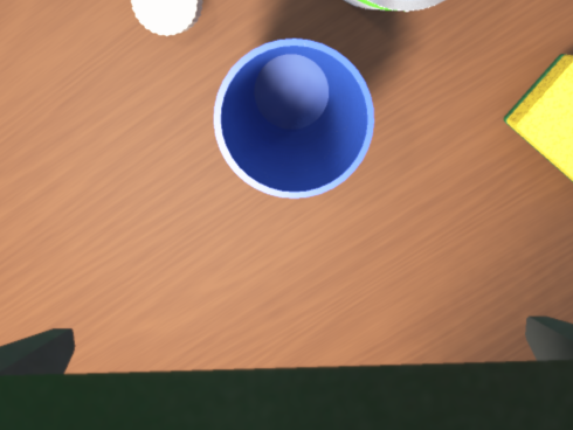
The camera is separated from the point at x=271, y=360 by 458 millimetres.
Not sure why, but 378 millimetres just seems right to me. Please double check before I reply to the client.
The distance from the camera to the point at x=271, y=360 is 458 millimetres.
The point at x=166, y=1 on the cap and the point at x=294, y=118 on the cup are 103 millimetres apart.
